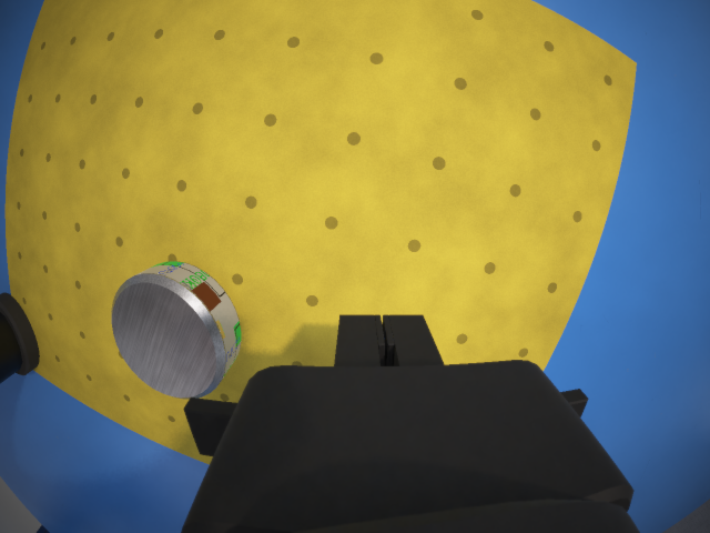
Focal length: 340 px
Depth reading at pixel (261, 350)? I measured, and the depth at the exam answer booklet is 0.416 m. 0.207 m
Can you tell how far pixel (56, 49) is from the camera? 0.151 m
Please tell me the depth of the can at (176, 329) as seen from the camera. 0.167 m
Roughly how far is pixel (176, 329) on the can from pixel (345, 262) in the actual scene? 0.103 m
